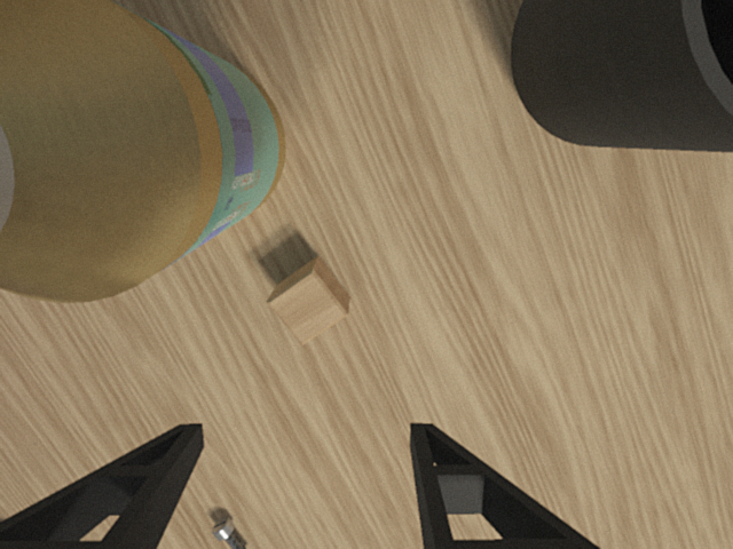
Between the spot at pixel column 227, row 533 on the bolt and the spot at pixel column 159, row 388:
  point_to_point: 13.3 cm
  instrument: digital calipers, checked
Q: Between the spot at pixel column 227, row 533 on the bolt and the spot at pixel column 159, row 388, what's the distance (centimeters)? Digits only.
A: 13.3
